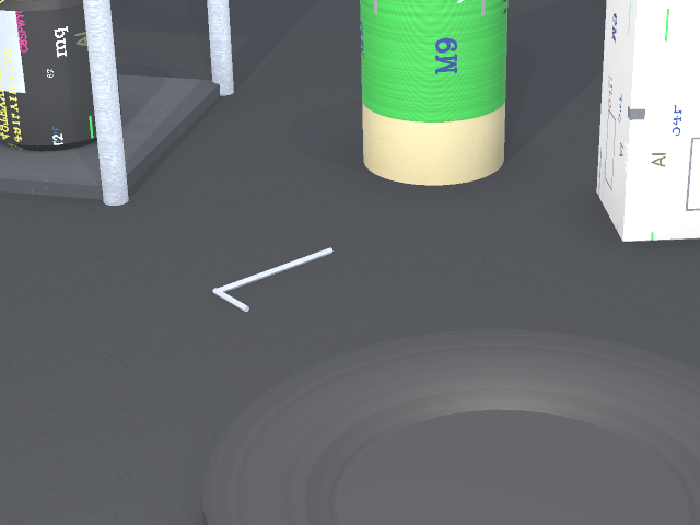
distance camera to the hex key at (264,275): 780mm
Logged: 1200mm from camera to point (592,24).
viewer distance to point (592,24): 1200mm
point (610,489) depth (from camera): 596mm
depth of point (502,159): 926mm
